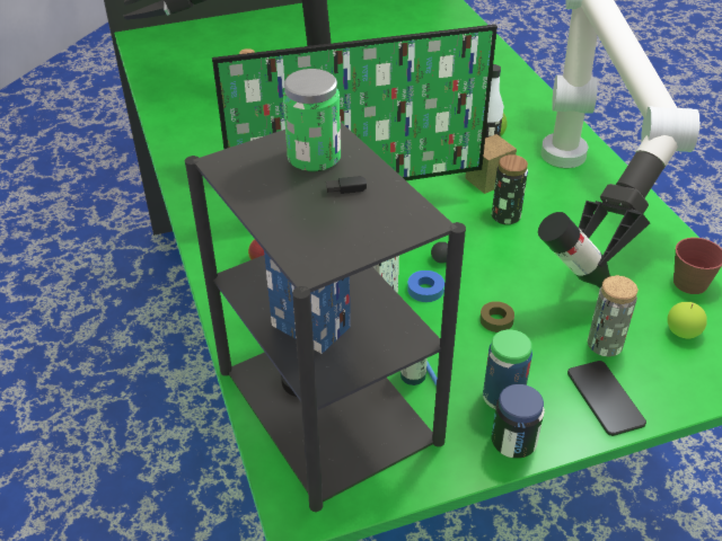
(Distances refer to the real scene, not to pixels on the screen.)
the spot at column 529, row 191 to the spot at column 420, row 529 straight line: 86 cm
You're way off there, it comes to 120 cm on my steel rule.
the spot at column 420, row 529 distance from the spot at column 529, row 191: 120 cm
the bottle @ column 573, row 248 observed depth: 210 cm
